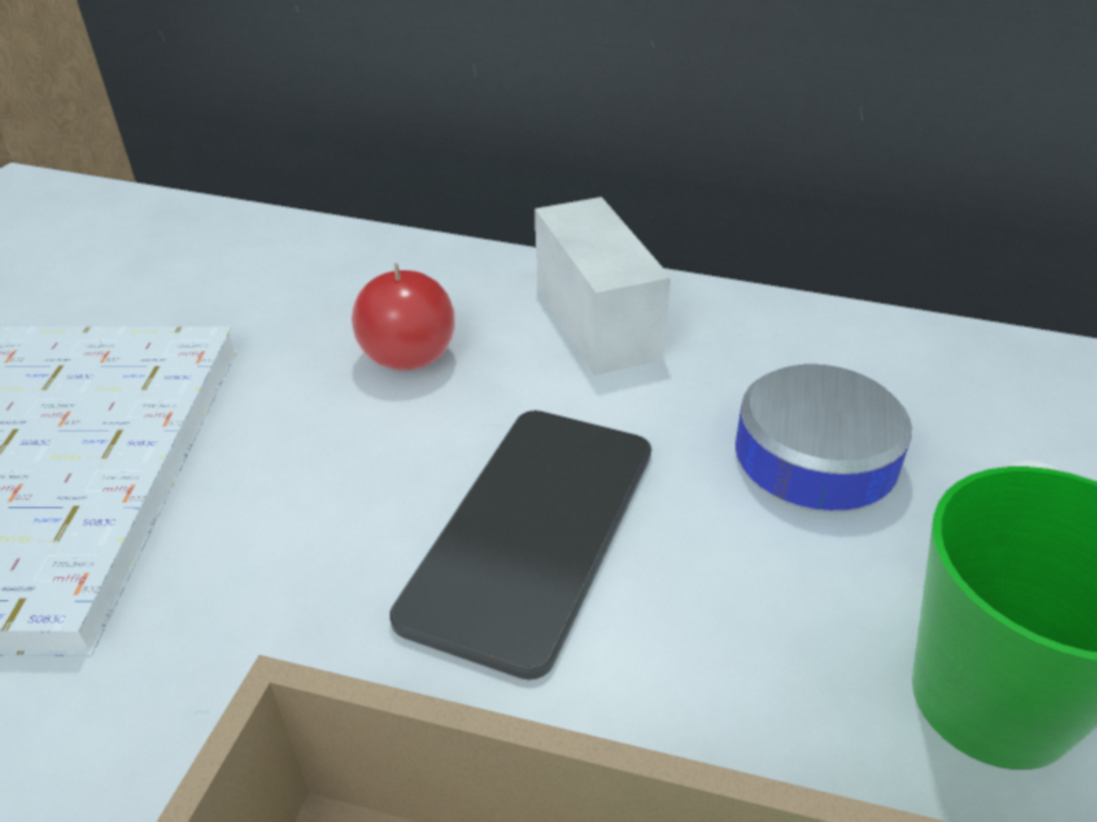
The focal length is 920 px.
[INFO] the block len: 12.2 centimetres
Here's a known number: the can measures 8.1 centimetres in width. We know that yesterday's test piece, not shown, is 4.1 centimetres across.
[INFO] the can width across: 8.1 centimetres
